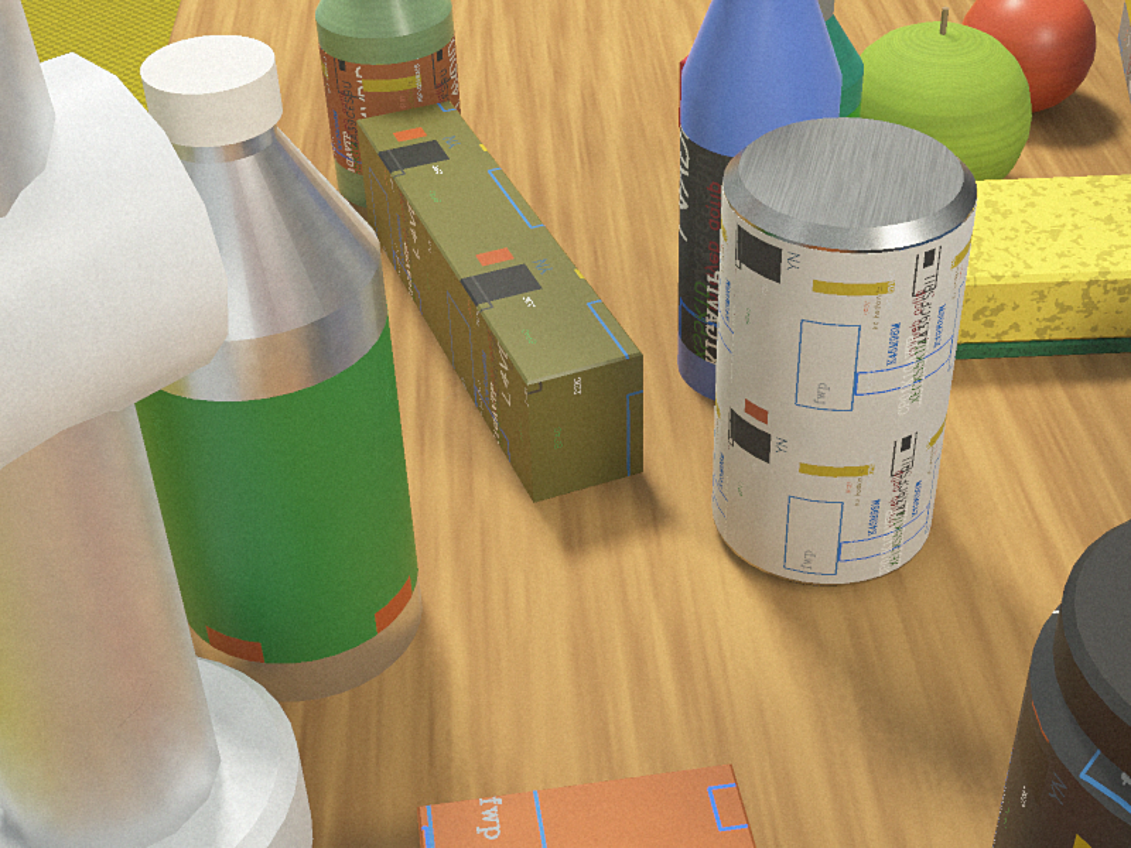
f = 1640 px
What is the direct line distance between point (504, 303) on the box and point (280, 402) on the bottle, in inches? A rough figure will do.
6 inches.
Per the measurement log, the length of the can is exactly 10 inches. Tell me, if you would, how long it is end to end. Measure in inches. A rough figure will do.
10 inches.
